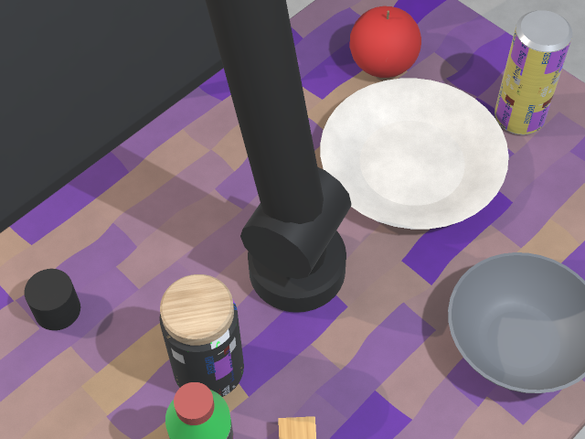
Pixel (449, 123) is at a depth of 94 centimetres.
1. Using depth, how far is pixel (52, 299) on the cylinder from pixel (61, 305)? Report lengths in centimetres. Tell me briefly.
It comes to 1 cm.
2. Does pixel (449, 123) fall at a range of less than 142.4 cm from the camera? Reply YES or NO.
YES
